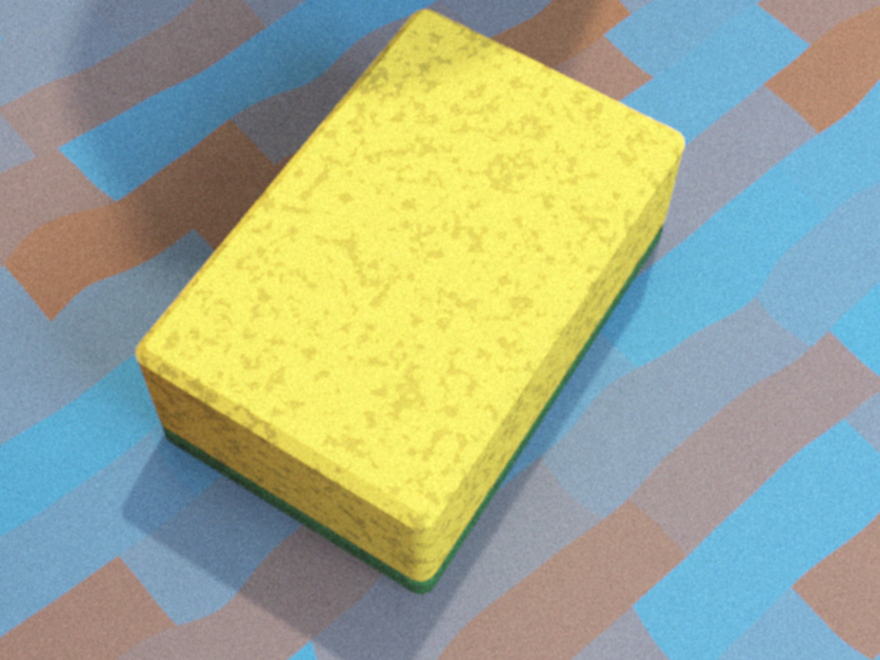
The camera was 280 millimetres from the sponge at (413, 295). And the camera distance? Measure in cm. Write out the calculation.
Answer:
Distance = 28.0 cm, as given
Answer: 28.0 cm
